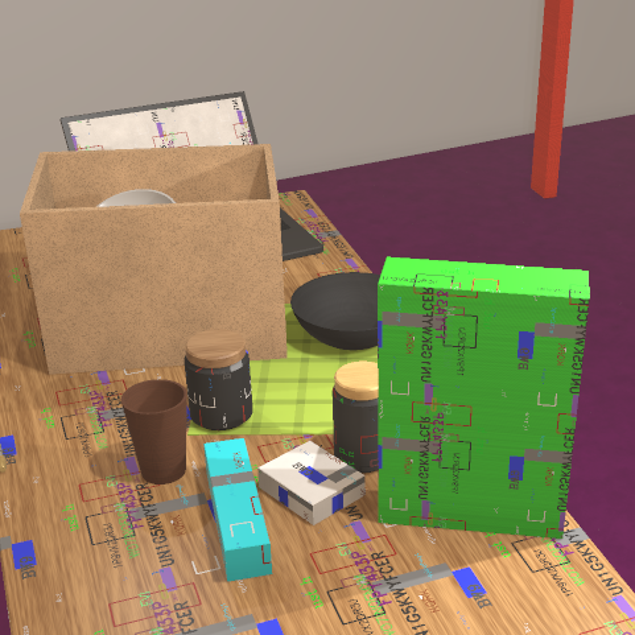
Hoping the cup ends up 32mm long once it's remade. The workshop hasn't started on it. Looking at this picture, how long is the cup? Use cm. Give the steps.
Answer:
Distance ≈ 122.9 cm
Endpoints: (154, 380), (154, 483)
Apparent span = 483 - 380 = 103 px
Focal length ≈ 1120 px
Real span = distance * apparent span / focal length = 122.9 * 103 / 1120 = 11.3 cm
